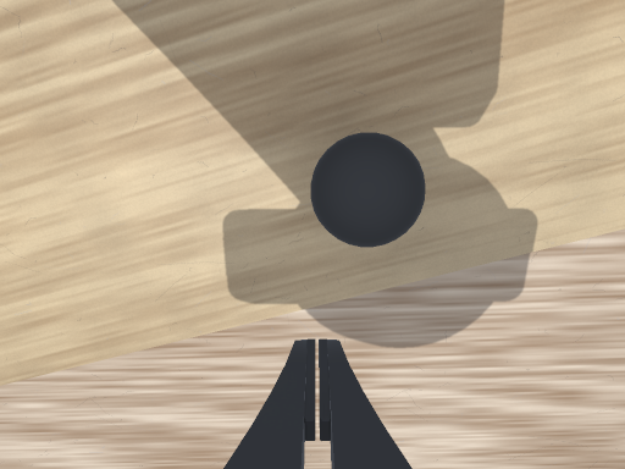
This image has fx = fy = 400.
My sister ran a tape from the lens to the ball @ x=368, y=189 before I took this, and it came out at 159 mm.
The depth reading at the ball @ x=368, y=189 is 159 mm.
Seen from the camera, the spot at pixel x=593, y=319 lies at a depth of 238 mm.
